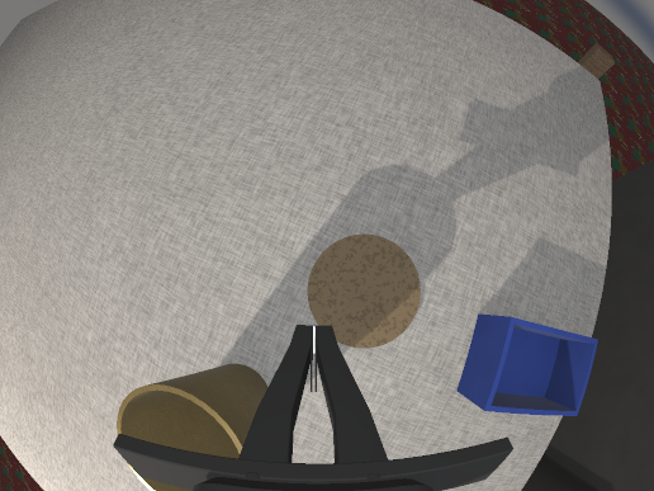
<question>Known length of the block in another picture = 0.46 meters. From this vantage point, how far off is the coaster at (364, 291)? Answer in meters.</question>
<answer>0.214</answer>
